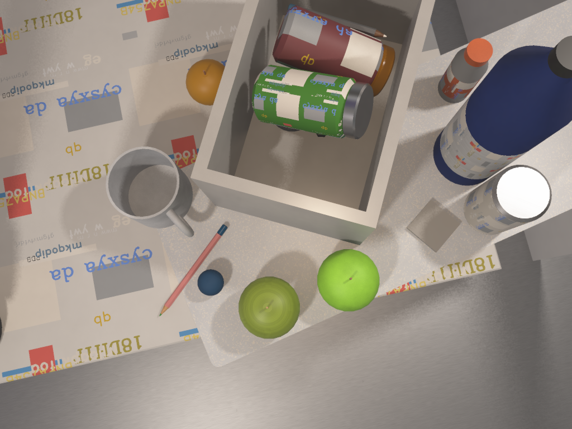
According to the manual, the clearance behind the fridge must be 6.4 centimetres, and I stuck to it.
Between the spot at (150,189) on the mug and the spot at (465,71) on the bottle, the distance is 43 centimetres.
